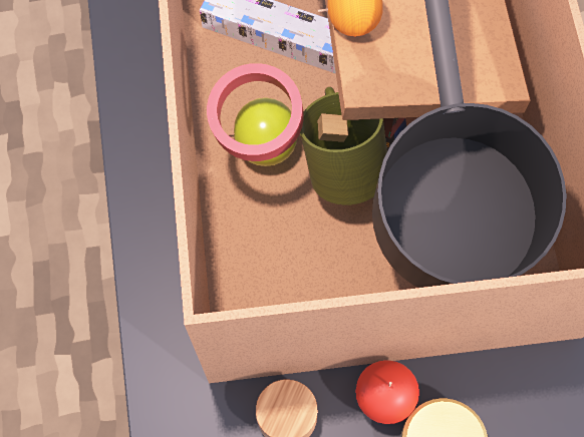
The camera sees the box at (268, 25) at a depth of 44.5 inches.
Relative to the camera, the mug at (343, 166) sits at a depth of 38.3 inches.
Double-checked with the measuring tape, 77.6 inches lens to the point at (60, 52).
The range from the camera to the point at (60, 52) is 77.6 inches.
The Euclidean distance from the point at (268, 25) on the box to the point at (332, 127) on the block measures 7.6 inches.
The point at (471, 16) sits 40.1 inches from the camera.
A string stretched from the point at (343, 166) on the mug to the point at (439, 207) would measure 4.1 inches.
